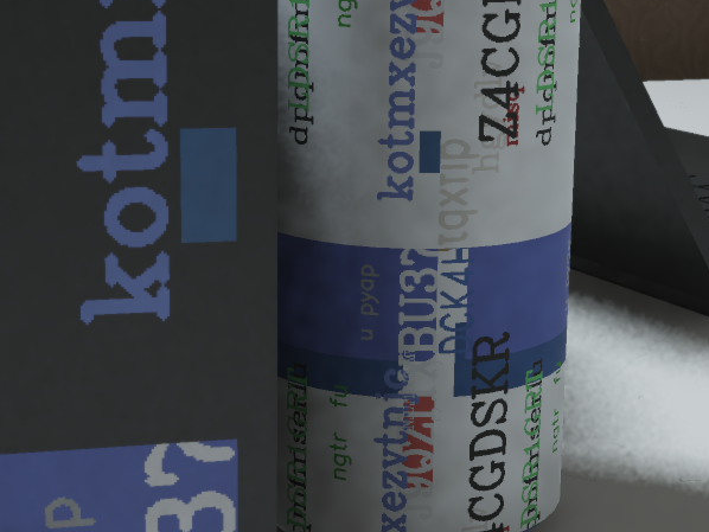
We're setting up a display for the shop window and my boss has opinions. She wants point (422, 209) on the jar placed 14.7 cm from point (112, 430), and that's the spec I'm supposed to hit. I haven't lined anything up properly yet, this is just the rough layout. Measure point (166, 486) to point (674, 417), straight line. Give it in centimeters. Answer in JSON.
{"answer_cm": 24.4}
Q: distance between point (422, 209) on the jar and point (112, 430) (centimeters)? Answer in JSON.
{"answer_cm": 11.6}
